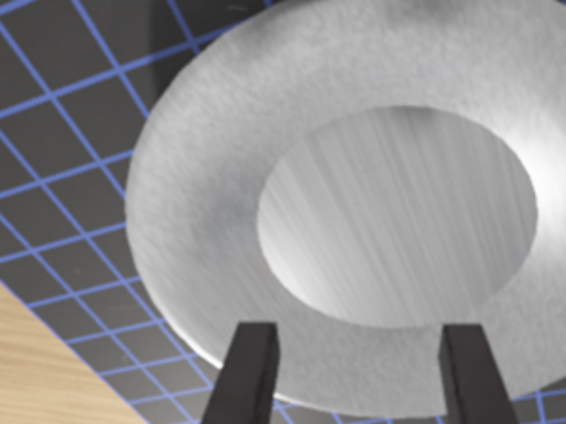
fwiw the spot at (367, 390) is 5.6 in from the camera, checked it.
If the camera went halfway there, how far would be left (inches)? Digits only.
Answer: 2.8
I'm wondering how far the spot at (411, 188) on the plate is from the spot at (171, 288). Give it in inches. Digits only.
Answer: 2.5
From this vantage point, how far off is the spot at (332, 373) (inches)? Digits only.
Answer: 5.6
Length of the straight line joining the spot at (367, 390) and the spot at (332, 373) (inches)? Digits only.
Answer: 0.5
